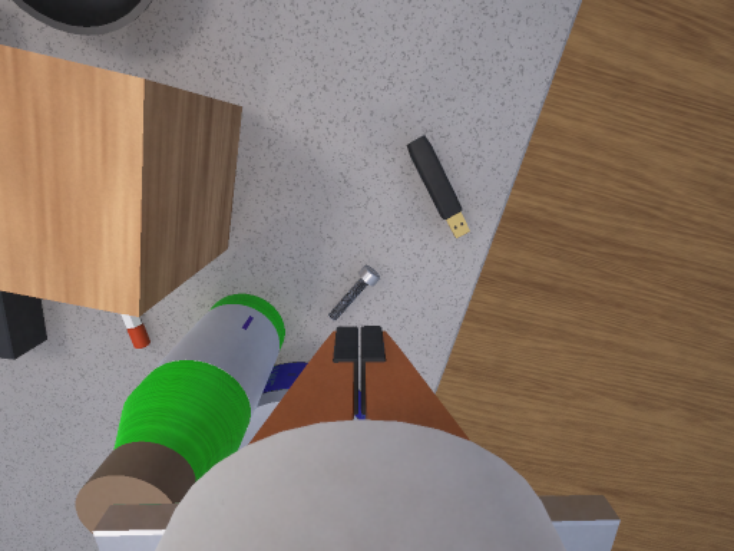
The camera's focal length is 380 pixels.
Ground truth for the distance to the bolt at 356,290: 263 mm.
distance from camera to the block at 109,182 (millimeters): 142
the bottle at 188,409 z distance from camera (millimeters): 169
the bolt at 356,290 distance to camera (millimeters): 263
